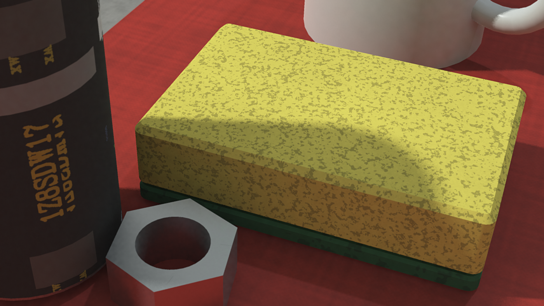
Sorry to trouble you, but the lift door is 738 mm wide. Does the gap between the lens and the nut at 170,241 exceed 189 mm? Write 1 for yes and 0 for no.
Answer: 1
